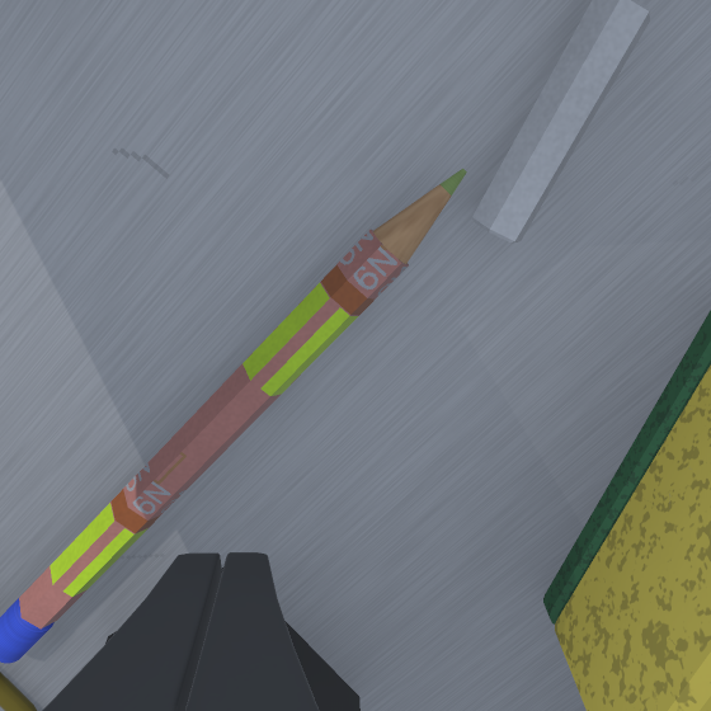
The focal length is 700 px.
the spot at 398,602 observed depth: 13.5 cm
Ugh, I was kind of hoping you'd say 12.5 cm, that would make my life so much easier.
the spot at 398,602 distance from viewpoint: 13.5 cm
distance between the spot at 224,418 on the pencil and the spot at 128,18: 5.7 cm
